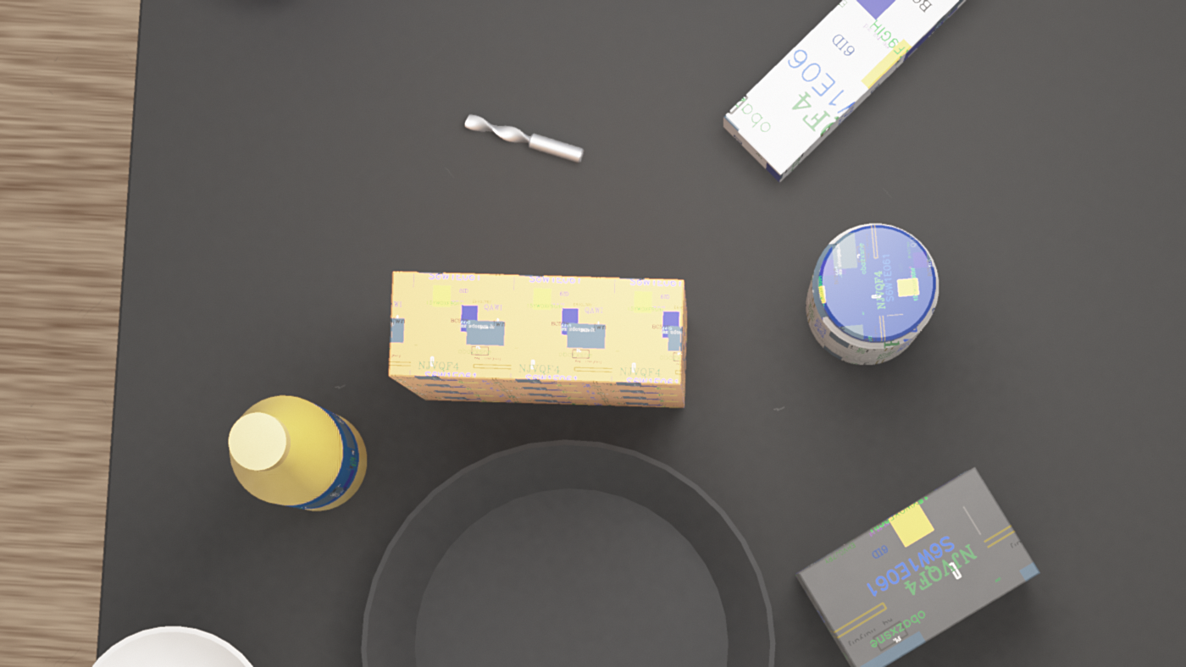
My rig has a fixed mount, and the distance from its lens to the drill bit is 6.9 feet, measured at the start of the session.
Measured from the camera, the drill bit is 6.9 feet away.
